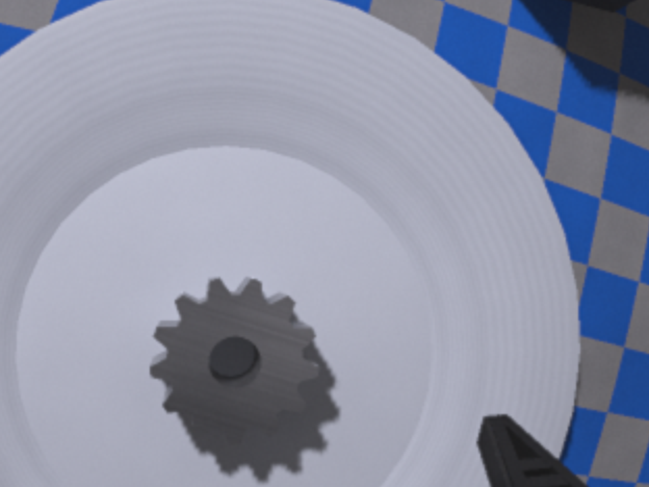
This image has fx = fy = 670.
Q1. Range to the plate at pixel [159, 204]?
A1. 176 mm

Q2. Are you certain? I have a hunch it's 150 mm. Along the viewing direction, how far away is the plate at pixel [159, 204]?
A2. 176 mm

